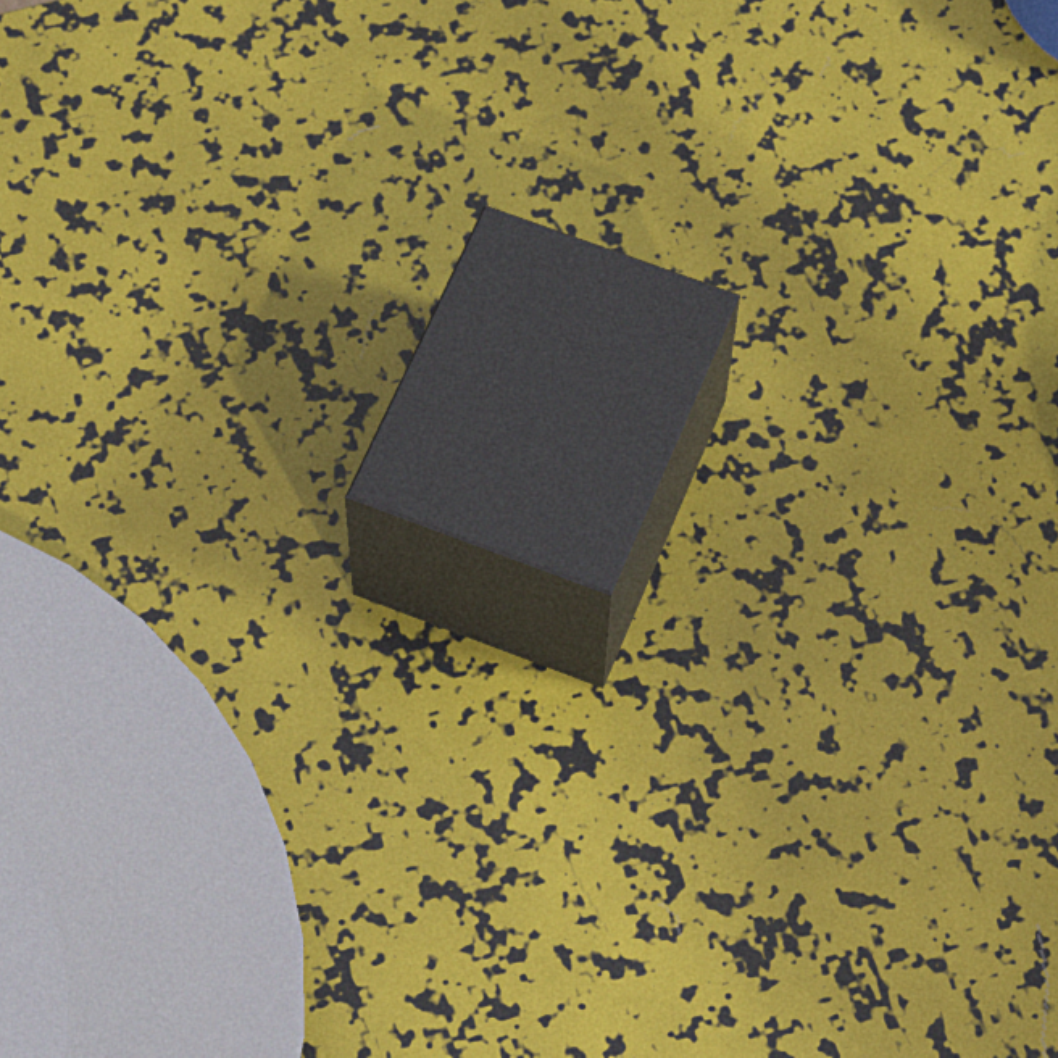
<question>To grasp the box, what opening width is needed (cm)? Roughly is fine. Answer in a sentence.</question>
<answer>The physical width of the box comes out to 8 cm.</answer>
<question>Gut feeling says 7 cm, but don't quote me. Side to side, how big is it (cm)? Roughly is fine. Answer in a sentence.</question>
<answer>The box measures 8 cm across.</answer>
